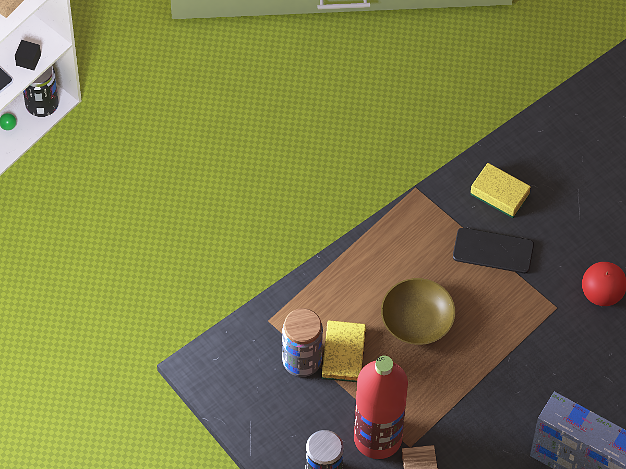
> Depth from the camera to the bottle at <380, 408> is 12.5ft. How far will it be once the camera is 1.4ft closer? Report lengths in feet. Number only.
11.1
